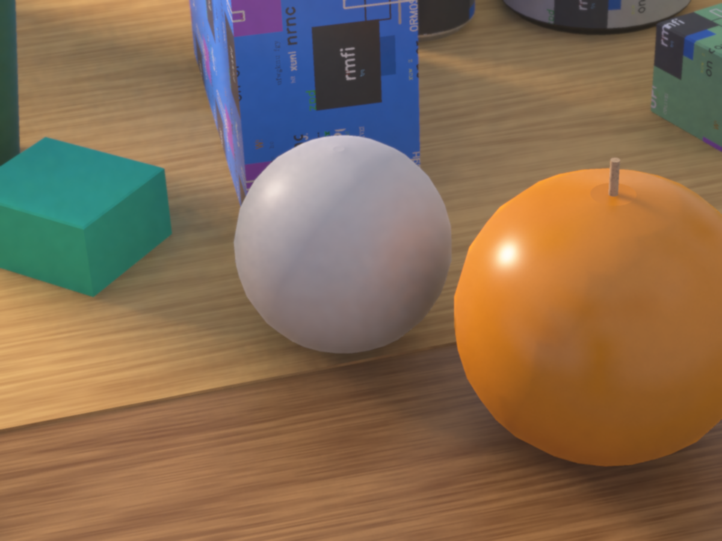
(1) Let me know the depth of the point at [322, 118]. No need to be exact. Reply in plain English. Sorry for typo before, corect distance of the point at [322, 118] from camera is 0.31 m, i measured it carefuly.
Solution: Measured from the camera, the point at [322, 118] is 0.31 m away.
